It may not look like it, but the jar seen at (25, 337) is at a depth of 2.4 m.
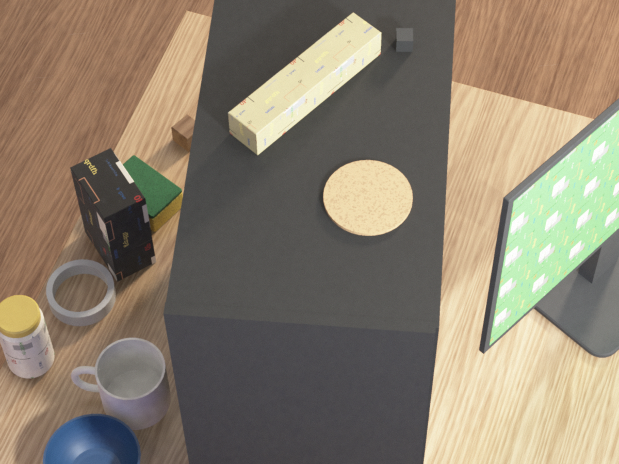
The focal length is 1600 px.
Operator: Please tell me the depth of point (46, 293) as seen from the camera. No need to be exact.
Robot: 2.6 m
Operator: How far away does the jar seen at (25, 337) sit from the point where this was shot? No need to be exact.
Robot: 2.4 m
